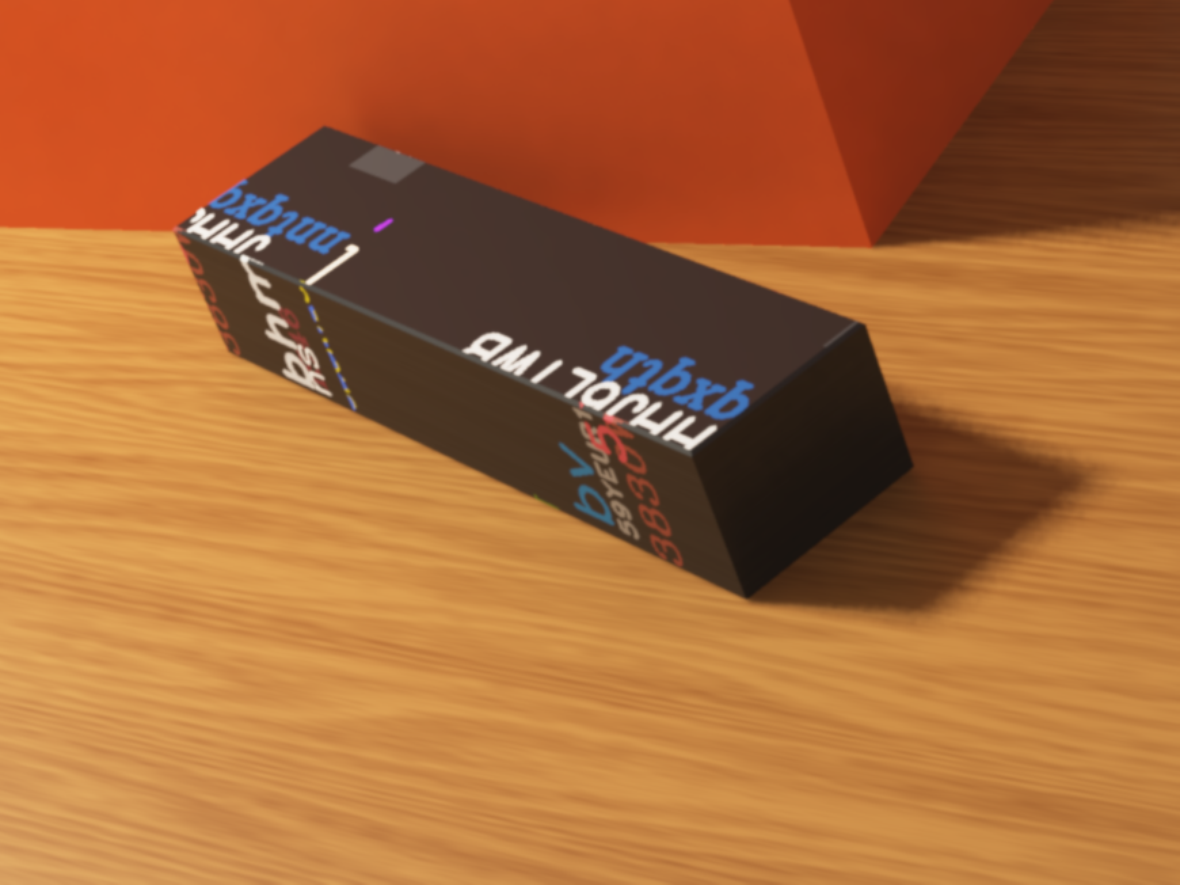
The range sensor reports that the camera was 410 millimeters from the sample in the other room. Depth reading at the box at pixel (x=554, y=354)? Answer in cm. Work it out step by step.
Physical size: about 5.7 cm
Endpoints: (483, 472), (600, 227)
Size in pixels = sqrt((600 - 483)^2 + (472 - 227)^2) = 272 px
Focal length: about 3510 px
Depth = focal length * physical size / size in pixels = 3510 * 5.7 / 272 = 73.6 cm
